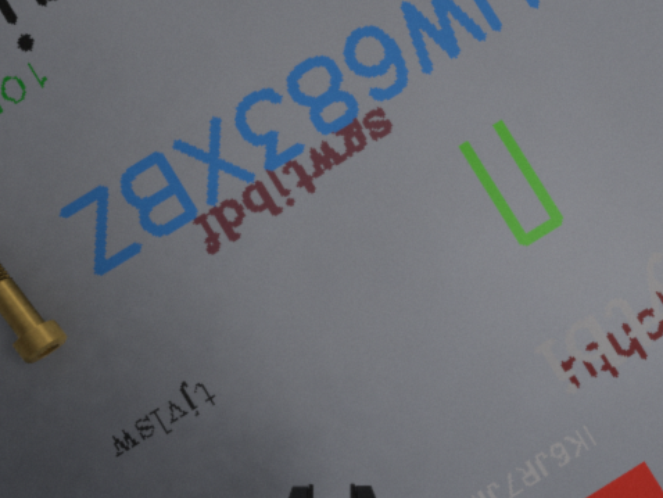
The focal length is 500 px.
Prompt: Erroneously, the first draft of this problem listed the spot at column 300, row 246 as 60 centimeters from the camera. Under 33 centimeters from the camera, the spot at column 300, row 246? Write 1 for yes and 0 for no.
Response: 1

